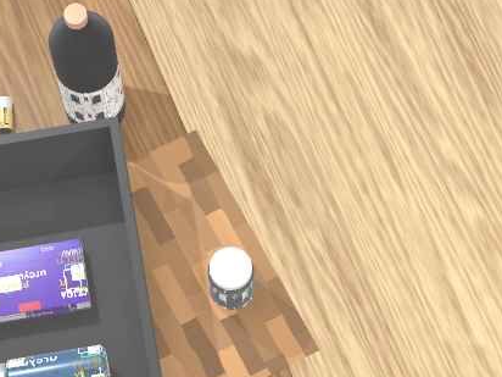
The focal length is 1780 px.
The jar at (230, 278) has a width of 0.06 meters.
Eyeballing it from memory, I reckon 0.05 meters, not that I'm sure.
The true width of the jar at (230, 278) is 0.06 meters.
